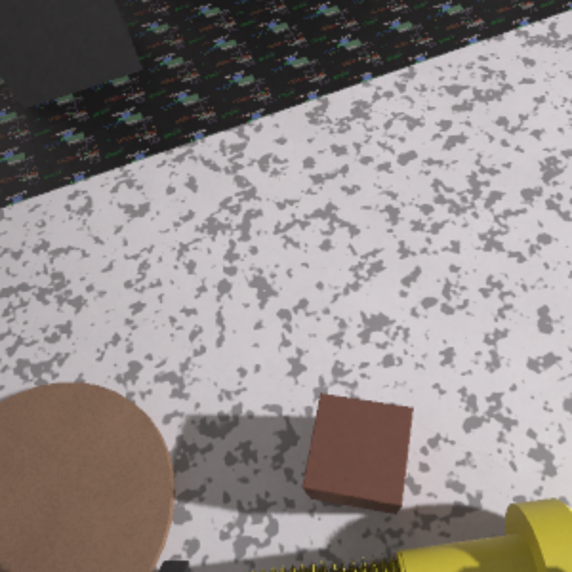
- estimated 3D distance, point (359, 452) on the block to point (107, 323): 5.2 inches
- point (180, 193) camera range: 10.5 inches
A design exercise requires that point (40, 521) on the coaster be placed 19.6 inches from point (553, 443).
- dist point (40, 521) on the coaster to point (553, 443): 7.6 inches
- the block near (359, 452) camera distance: 6.3 inches
